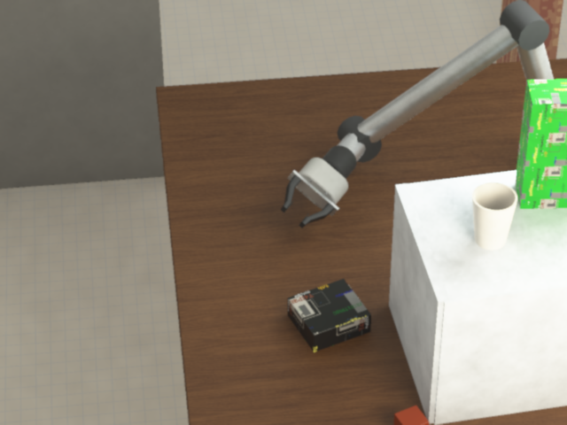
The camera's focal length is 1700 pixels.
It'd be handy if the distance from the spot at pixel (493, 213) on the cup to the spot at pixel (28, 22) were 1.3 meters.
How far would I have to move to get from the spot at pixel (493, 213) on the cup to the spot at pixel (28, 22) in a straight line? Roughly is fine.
1.6 meters or so.
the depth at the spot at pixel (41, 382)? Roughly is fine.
3.6 meters from the camera.
